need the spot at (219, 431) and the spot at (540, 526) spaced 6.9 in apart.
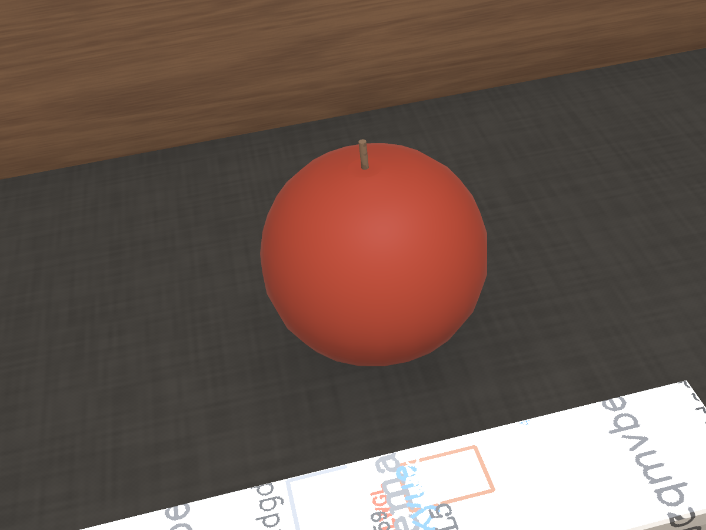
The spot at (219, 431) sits 12.6 in from the camera.
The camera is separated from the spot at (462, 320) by 12.3 in.
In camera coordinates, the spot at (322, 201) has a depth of 11.7 in.
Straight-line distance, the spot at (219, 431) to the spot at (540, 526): 5 in.
